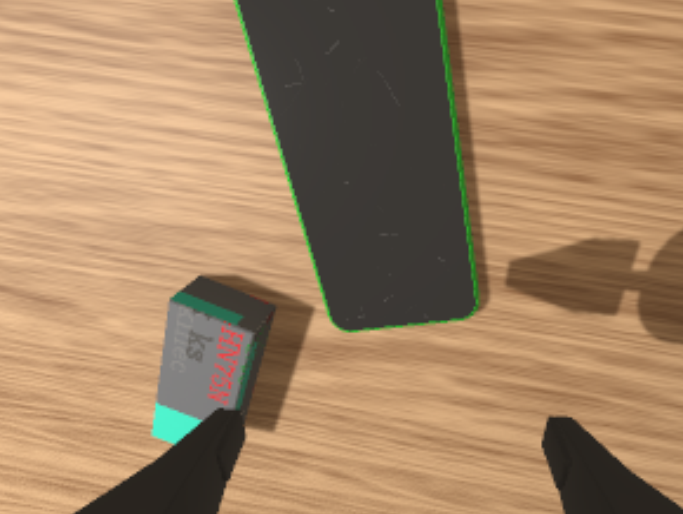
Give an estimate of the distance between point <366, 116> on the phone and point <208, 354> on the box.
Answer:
13.6 centimeters
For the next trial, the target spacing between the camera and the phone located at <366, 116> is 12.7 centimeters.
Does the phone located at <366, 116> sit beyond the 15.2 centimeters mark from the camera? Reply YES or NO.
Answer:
YES.
